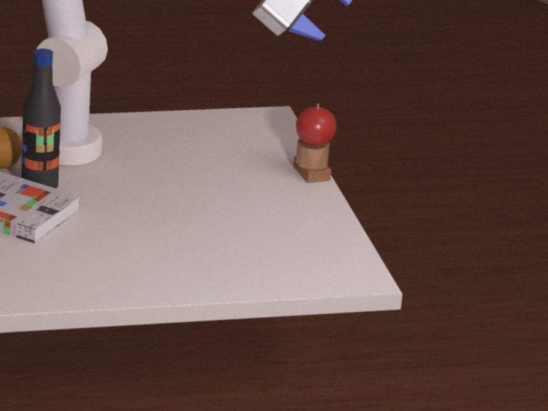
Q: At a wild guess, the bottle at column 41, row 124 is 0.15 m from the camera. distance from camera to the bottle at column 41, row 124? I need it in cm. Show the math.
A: True size ≈ 5.9 cm
Edges: (22, 117), (60, 118)
Apparent size = √((60 - 22)² + (118 - 117)²) = 38 px
Focal length ≈ 2070 px
Depth = focal length · true size / apparent size = 2070 · 5.9 / 38 = 321.4 cm
